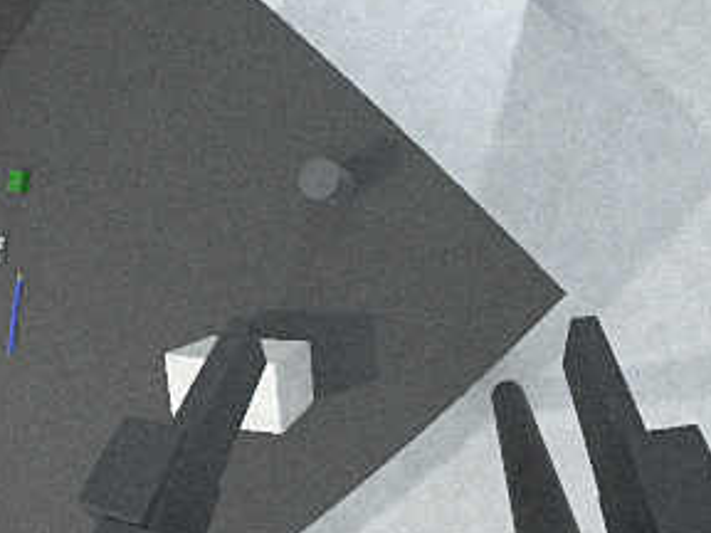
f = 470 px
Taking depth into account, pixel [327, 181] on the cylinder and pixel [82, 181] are 33.9 centimeters apart.
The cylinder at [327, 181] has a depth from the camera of 36.6 centimeters.
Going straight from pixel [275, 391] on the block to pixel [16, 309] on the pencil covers 44.7 centimeters.
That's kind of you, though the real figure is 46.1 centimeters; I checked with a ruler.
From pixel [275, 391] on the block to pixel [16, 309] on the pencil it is 46.1 centimeters.
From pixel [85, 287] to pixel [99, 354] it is 8.2 centimeters.
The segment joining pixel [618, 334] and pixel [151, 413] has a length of 113.6 centimeters.
